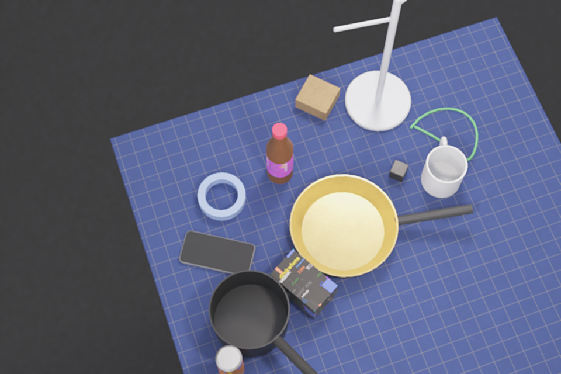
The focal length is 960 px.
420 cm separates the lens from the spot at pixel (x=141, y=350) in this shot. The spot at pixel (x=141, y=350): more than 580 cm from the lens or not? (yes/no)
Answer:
No
